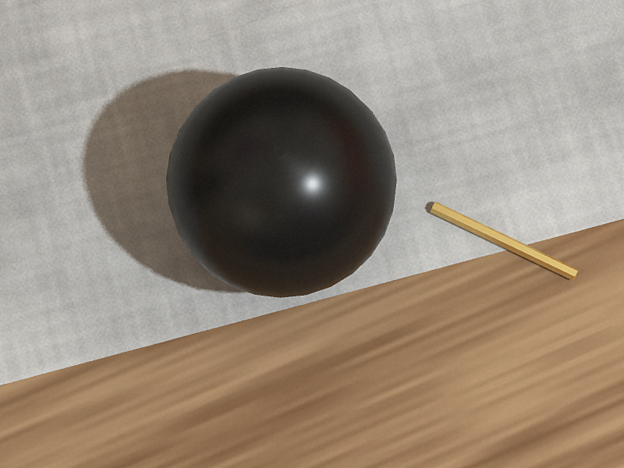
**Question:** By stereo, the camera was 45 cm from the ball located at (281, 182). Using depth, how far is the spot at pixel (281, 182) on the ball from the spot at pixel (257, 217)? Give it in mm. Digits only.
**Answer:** 10

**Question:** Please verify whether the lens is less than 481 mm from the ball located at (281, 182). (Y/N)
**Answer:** Y

